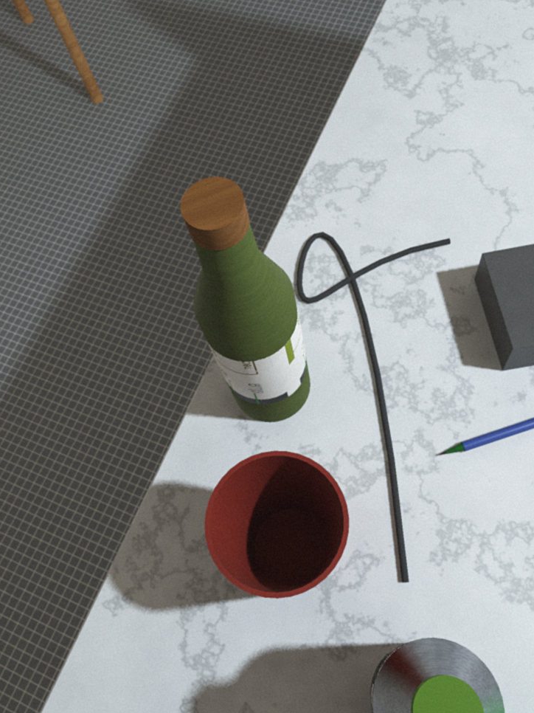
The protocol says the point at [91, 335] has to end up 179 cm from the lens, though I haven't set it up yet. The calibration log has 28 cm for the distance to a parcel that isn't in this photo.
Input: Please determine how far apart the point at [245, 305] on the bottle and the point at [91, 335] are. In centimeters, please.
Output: Looks like 109.2 cm.
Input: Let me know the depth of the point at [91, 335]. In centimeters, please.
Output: About 140.1 cm from the camera.
